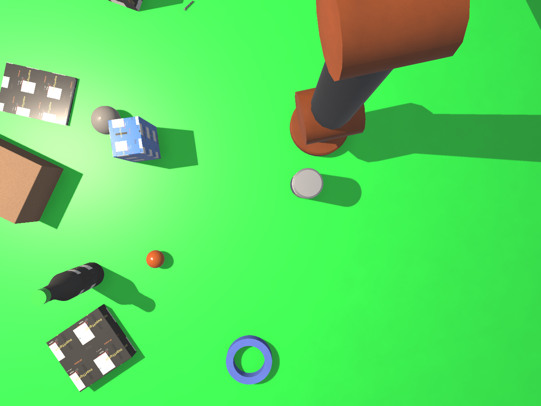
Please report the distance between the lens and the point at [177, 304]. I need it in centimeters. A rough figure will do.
100cm
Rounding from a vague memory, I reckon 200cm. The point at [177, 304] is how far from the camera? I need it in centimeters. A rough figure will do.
100cm
